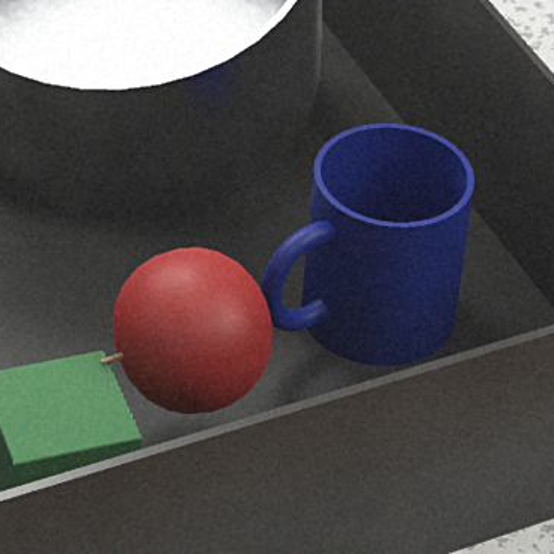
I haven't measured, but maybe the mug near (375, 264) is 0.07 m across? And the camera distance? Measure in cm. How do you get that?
Real size ≈ 7.7 cm
Edge pixels: (311, 211), (460, 277)
Apparent size = sqrt((460 - 311)^2 + (277 - 211)^2) = 163 px
Focal length ≈ 2930 px
Depth = focal length * real size / apparent size = 2930 * 7.7 / 163 = 138.4 cm
